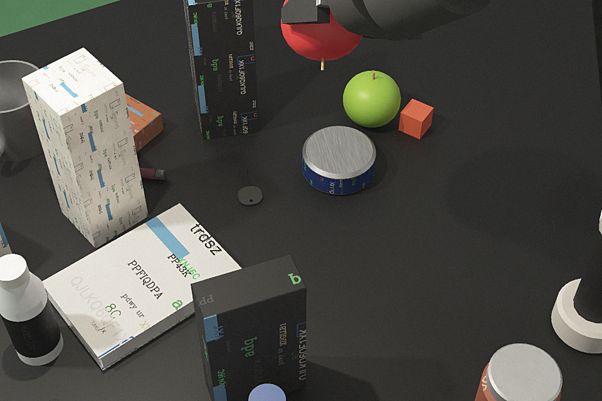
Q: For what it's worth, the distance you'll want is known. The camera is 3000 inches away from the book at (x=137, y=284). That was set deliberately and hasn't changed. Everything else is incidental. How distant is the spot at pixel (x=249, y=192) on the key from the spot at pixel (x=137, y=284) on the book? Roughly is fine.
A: approx. 7 inches
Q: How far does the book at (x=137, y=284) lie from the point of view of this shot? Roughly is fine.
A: 3000 inches can't be right. It looks like about 38 inches.
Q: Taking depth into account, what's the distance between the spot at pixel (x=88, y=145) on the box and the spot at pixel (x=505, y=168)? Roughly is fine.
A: approx. 19 inches
